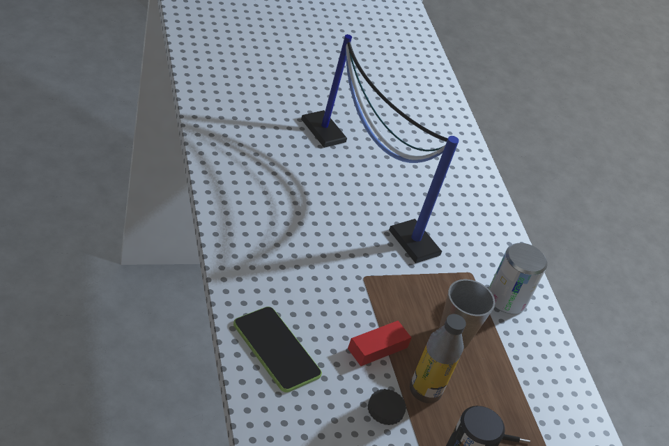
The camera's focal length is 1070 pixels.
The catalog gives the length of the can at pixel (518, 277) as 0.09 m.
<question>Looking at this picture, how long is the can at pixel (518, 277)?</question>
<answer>0.09 m.</answer>
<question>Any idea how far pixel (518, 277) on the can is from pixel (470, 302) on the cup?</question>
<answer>About 0.07 m.</answer>
